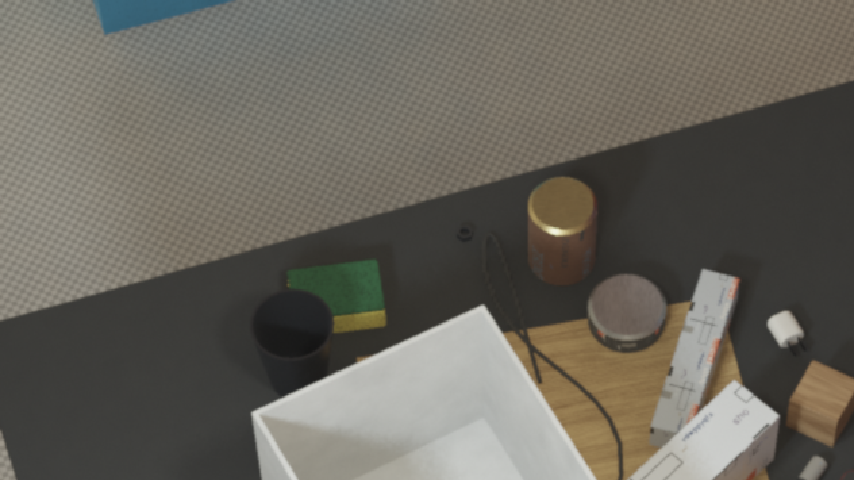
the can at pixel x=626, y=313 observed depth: 11 ft
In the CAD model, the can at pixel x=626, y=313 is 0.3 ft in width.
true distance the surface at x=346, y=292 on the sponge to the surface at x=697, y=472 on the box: 1.6 ft
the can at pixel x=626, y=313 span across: 0.3 ft
